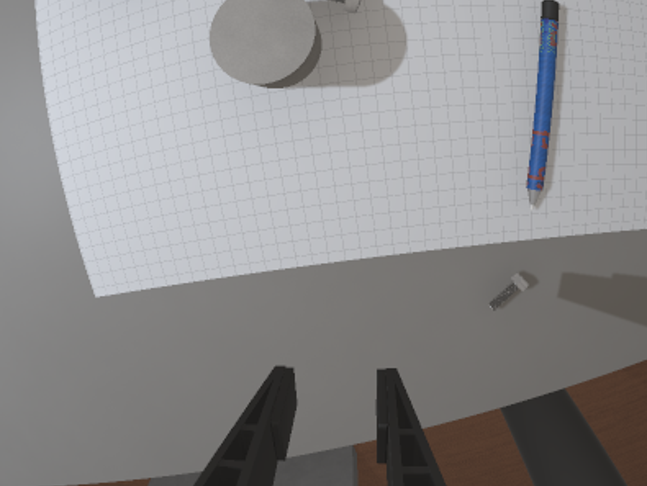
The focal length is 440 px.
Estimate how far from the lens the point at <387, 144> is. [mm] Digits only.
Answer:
205
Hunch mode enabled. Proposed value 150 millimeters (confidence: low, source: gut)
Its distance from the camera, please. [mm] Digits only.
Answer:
205
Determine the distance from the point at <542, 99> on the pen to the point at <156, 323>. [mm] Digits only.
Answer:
237
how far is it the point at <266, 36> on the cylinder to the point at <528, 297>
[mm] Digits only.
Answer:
185
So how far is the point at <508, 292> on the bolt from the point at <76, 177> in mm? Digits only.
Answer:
241
